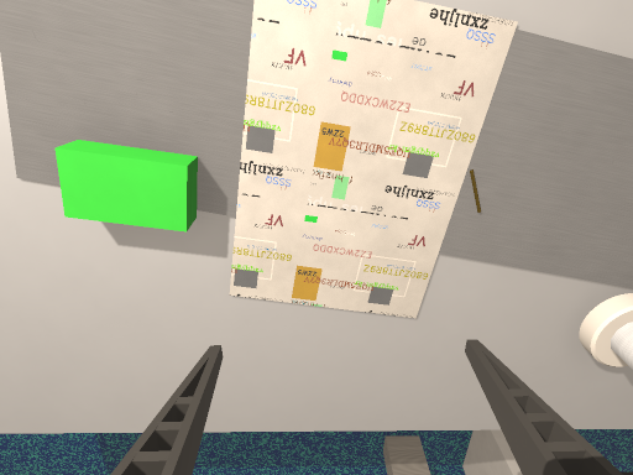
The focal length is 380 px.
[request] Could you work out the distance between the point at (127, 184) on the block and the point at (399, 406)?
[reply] around 41.5 cm
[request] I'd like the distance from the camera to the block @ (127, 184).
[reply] around 31.7 cm
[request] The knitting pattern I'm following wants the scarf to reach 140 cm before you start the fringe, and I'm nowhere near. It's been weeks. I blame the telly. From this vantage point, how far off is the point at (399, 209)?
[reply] around 37 cm
